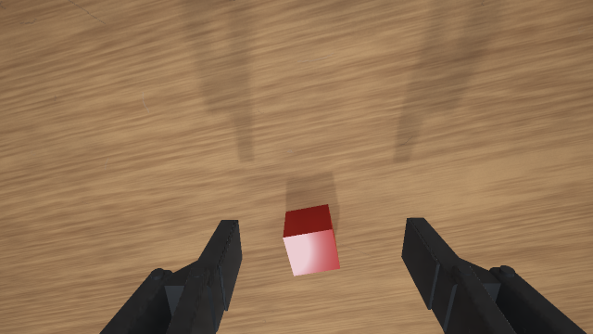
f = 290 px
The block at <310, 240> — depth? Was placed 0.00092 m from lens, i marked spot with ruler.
Roughly 0.17 m. The 0.00092 m figure must have the wrong number or unit.
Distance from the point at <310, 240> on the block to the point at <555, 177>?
0.16 m
